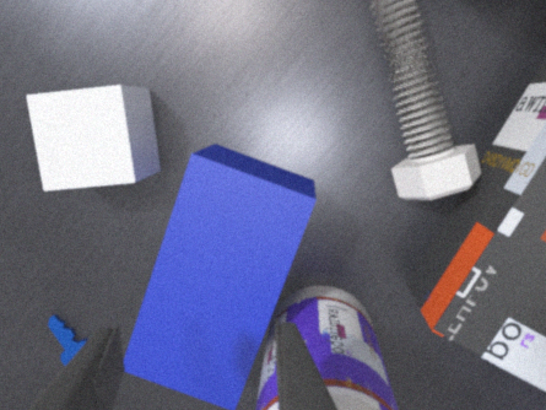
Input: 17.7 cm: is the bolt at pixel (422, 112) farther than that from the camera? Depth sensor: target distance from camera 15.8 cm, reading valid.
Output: No.
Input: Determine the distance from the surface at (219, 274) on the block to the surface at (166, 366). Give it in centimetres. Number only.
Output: 3.3
